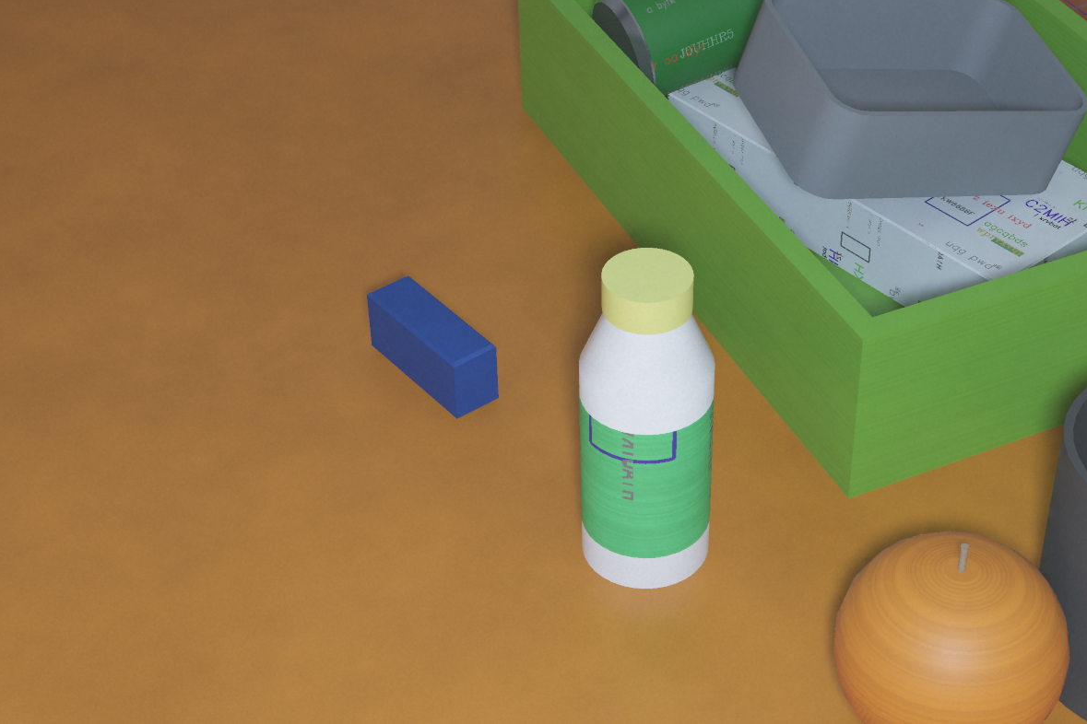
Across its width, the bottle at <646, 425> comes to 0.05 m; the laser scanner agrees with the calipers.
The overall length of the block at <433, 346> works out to 0.07 m.
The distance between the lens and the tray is 1 m.
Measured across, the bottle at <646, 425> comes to 0.05 m.
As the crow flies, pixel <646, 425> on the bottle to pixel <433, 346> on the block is 0.16 m.
